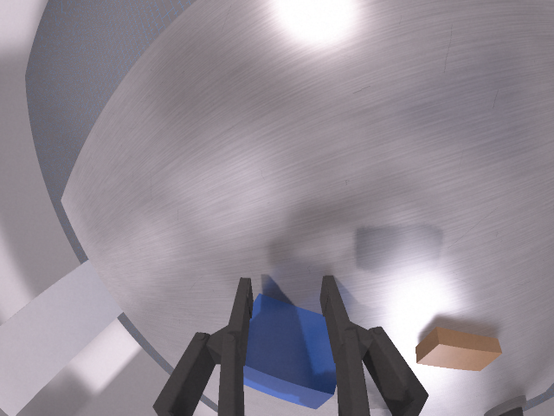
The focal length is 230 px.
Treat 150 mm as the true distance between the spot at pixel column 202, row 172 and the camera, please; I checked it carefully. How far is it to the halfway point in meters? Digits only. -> 0.075
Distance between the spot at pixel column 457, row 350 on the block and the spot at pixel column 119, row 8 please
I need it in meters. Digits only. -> 2.06
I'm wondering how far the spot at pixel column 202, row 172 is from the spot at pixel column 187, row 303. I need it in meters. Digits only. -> 0.167
